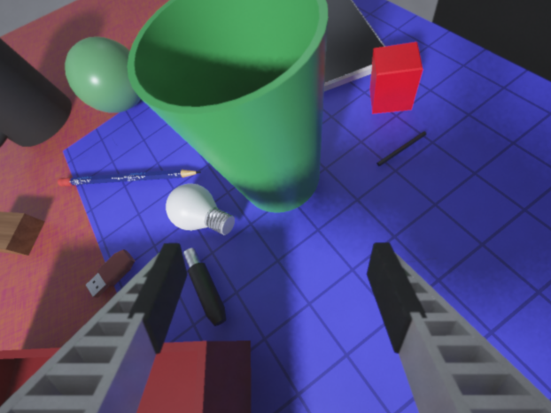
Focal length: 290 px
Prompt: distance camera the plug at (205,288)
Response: 175 mm.

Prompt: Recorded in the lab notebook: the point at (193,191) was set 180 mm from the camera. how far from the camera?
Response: 180 mm.

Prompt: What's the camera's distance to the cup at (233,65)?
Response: 155 mm.

